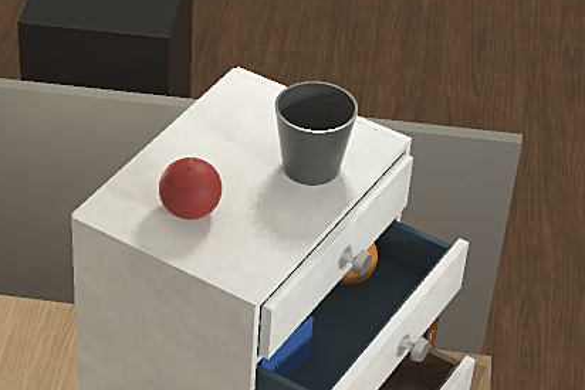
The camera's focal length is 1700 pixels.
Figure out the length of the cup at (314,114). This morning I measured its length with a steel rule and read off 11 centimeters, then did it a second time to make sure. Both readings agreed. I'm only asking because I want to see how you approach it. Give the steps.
True size ≈ 11.0 cm (as stated)
So the length is 11.0 cm.
